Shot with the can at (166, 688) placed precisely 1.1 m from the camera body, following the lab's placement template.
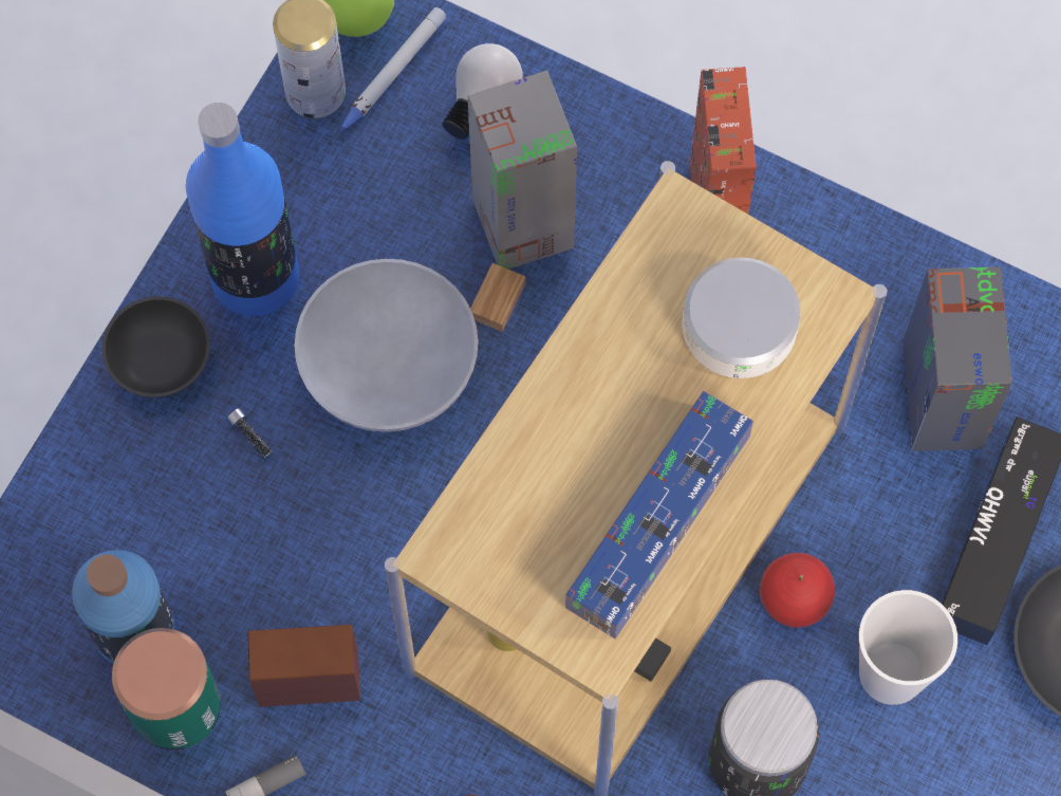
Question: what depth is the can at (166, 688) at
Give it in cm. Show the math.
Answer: Depth = 110.0 cm (as stated)
So the depth is 110.0 cm.
